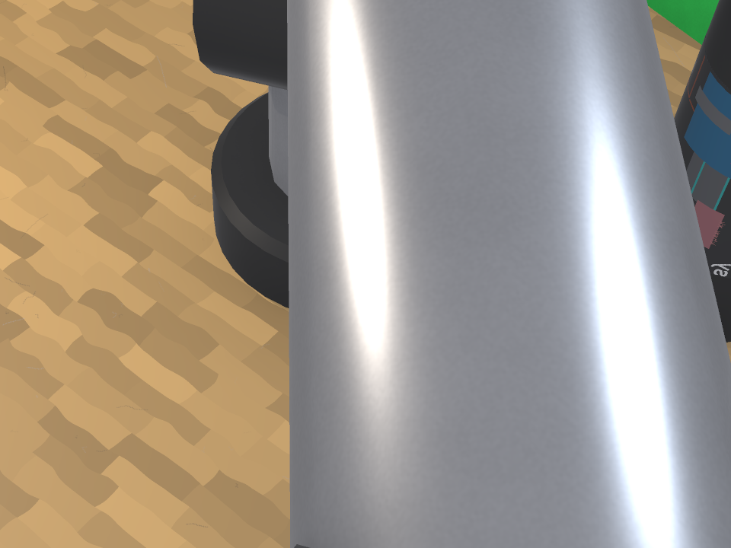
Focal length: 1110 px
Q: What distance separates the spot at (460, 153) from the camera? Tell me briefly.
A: Approximately 5.8 inches.
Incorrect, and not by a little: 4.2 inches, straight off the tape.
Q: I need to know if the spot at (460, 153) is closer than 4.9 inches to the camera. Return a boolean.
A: true
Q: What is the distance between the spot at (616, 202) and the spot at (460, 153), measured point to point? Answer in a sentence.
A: It comes to 0.6 inches.
